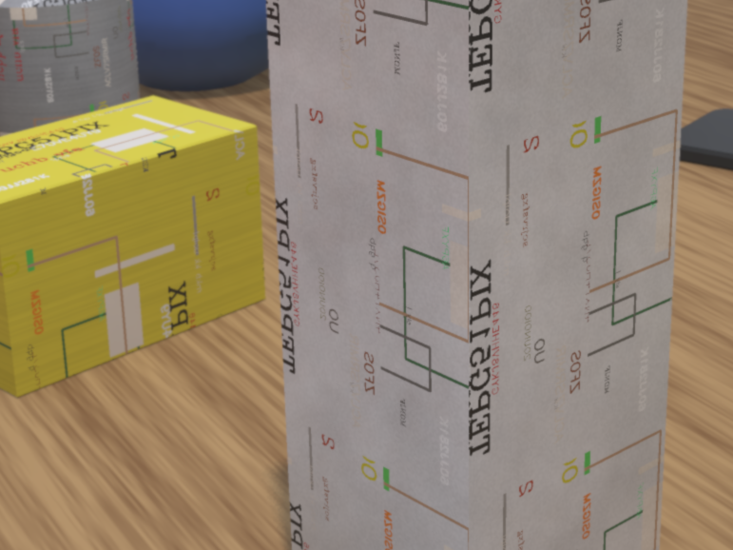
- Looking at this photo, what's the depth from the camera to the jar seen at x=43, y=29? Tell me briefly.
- Maybe 68.1cm.
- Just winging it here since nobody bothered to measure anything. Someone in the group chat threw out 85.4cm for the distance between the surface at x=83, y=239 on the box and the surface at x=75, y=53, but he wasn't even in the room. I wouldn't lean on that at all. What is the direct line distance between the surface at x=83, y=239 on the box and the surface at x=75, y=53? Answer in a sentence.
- It's about 16.3cm.
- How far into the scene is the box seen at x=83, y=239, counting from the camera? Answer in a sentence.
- The camera is 55.2cm from the box seen at x=83, y=239.
